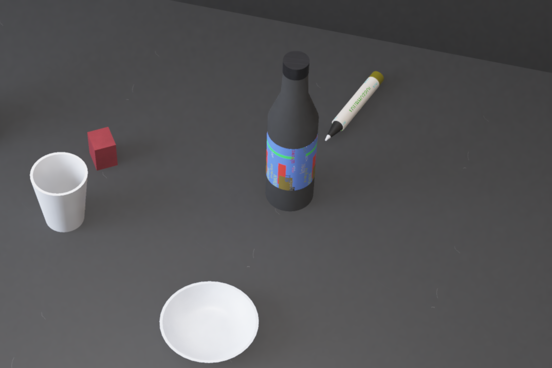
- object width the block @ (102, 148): 0.04 m.
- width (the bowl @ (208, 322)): 0.11 m.
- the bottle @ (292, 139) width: 0.06 m.
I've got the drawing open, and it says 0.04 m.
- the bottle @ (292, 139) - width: 0.04 m.
